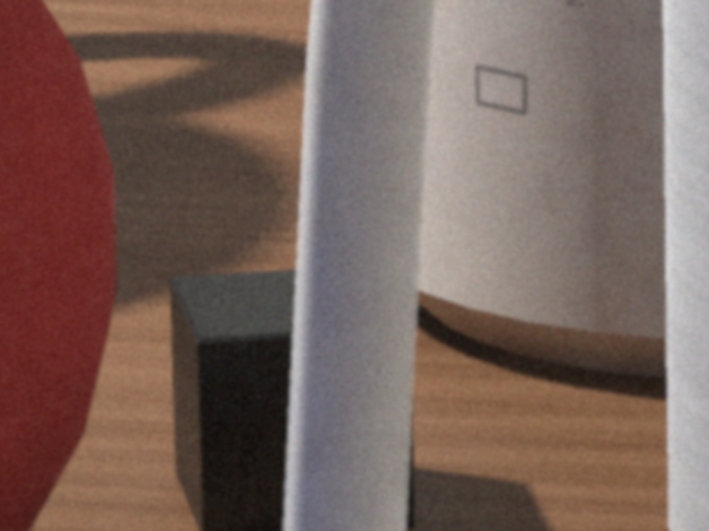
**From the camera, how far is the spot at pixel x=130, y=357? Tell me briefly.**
Depth: 880mm.

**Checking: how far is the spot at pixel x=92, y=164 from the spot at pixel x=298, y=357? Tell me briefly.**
Around 222mm, point to point.

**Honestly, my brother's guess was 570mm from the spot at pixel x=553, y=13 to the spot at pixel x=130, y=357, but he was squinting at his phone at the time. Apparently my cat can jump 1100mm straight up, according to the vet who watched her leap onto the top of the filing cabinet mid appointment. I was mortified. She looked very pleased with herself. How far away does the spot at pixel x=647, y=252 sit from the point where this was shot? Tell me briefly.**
Roughly 861mm from the viewpoint.

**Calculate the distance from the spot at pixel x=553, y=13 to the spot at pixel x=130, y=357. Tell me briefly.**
It's about 56mm.

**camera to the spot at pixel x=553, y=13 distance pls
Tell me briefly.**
Roughly 858mm.

